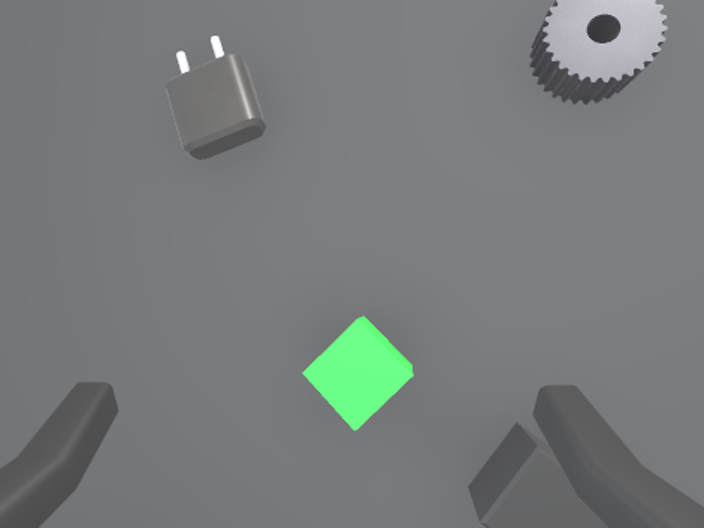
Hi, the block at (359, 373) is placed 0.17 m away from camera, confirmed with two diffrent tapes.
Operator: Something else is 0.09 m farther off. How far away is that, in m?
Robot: 0.26
